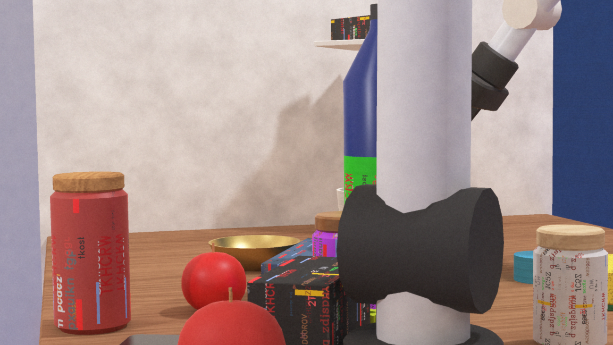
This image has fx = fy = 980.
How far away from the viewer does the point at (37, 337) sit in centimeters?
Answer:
397.3
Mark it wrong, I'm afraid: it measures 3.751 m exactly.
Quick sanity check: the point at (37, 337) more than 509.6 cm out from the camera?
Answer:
no
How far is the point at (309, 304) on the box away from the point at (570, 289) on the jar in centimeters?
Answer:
21
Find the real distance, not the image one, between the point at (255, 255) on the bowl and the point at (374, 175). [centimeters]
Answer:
25.1
